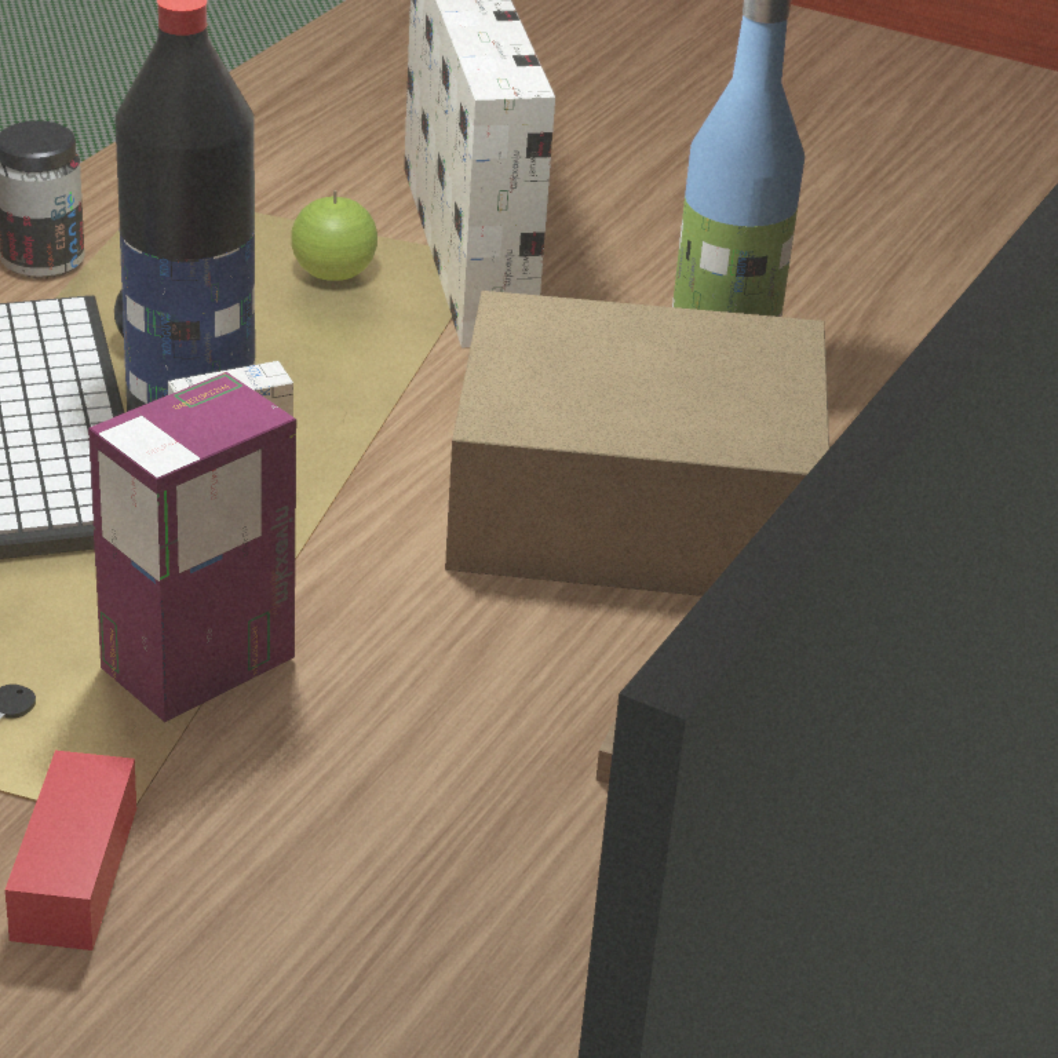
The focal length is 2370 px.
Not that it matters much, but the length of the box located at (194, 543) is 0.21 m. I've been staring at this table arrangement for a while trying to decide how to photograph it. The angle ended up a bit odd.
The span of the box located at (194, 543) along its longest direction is 0.21 m.
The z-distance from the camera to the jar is 1.98 m.
